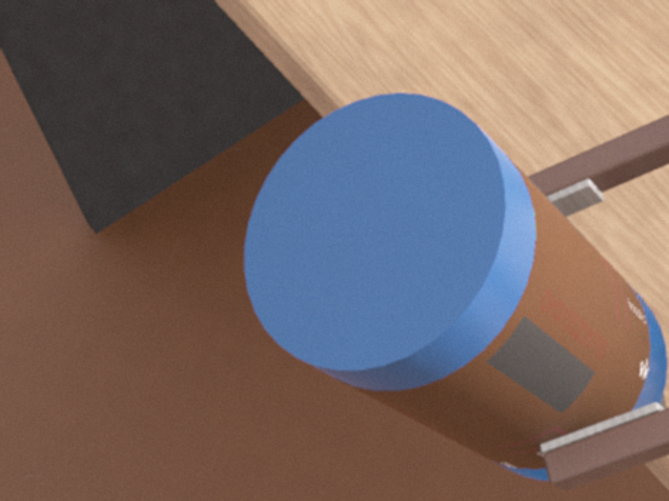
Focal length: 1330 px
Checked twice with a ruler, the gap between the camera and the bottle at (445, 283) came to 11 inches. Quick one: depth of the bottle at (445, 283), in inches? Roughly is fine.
11 inches.
